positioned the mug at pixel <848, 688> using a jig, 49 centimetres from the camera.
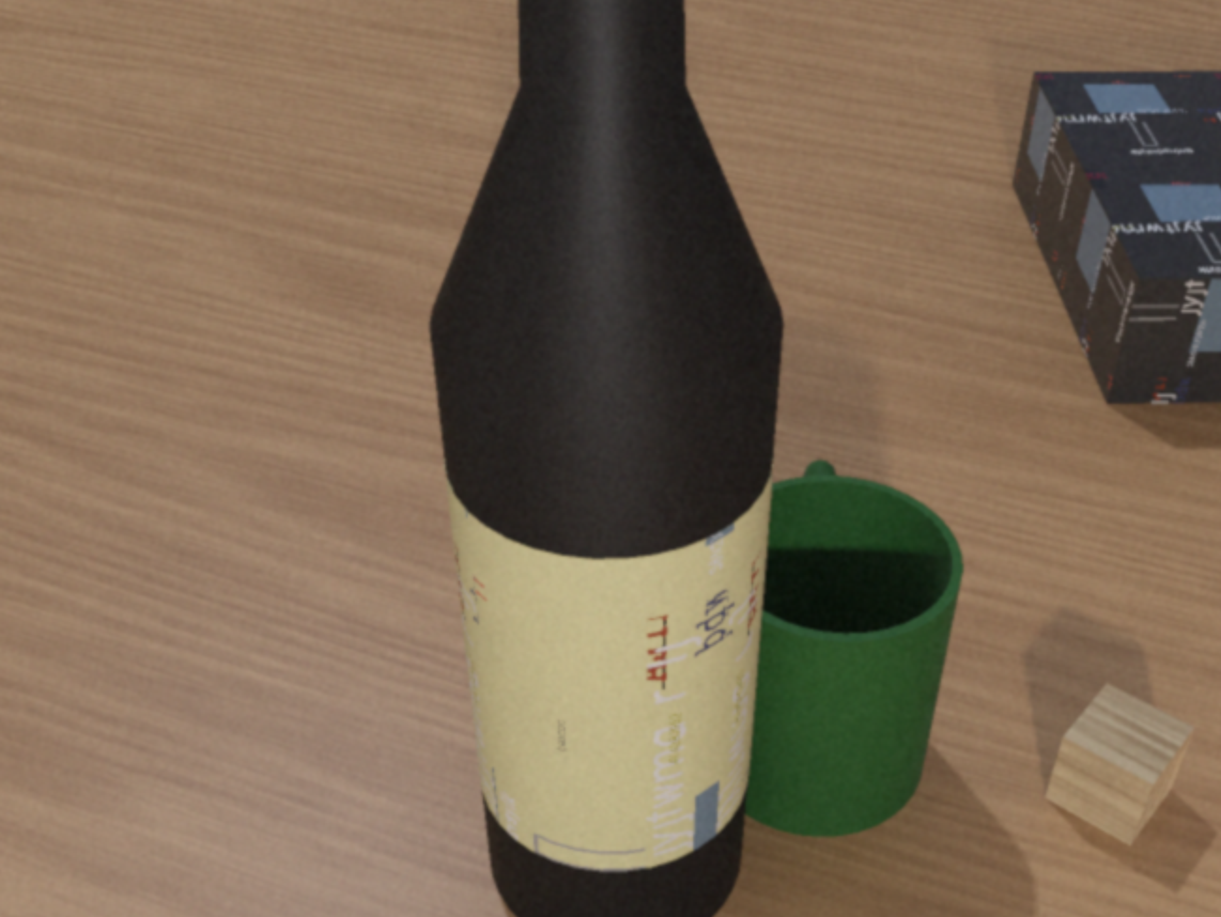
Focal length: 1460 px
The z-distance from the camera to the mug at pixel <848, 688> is 49 centimetres.
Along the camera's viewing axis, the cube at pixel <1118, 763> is 52.6 centimetres out.
